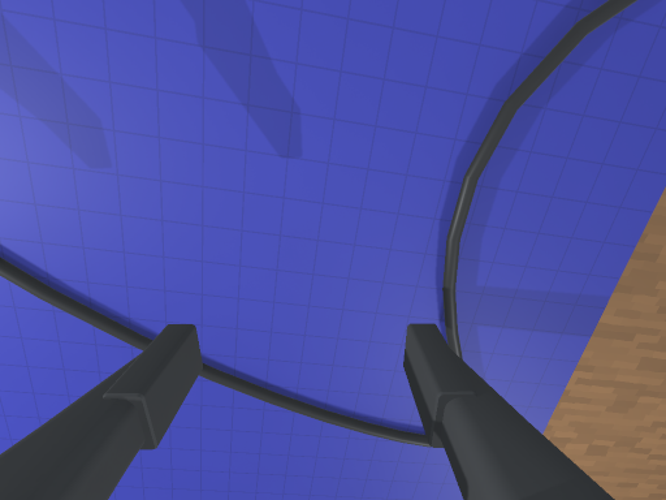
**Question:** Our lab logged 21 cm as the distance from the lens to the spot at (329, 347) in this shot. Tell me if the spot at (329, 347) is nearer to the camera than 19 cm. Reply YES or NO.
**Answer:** NO

